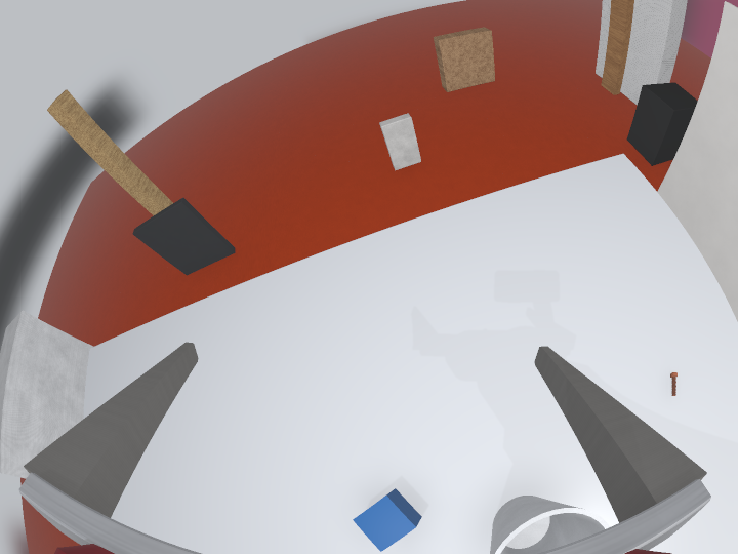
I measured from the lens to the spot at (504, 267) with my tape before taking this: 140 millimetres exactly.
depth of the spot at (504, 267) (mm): 140
